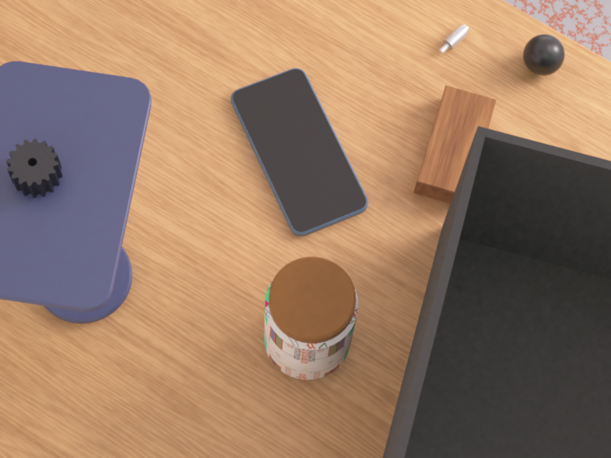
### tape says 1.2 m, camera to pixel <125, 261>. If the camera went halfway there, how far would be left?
0.6 m

